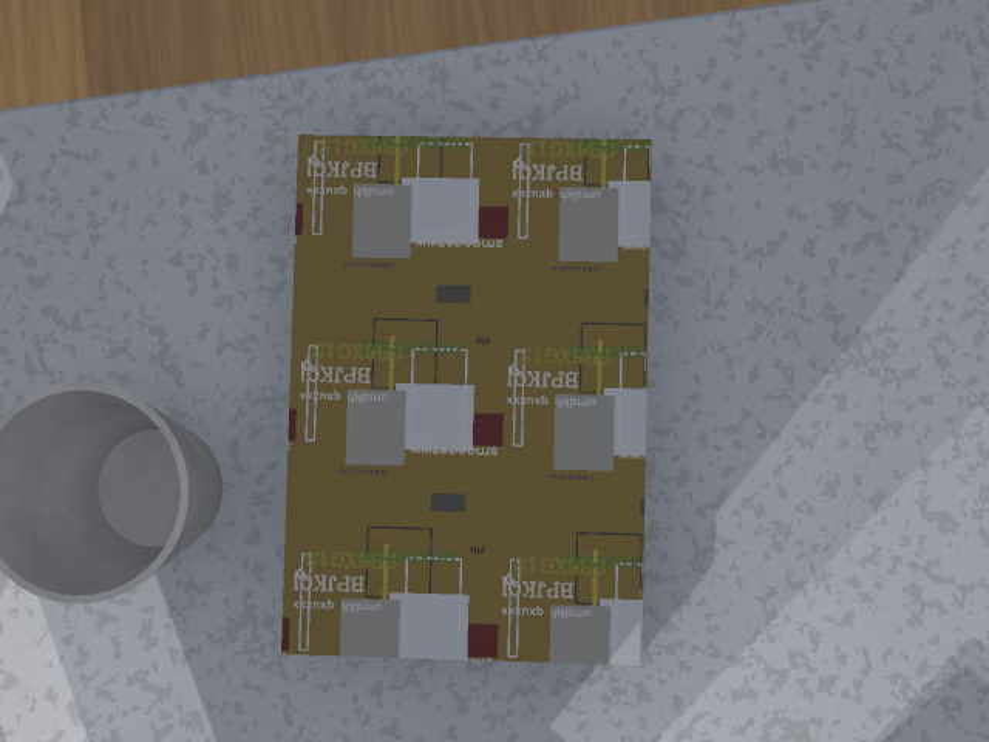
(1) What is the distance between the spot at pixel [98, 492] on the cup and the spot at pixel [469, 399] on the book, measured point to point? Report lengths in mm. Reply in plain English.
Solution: Just about 168 mm.
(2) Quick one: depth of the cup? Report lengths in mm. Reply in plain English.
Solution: I'd estimate 655 mm.
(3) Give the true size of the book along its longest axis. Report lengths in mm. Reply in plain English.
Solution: Around 215 mm, longest side.
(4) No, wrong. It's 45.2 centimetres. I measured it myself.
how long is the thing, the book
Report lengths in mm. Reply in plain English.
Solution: It's 452 mm long.
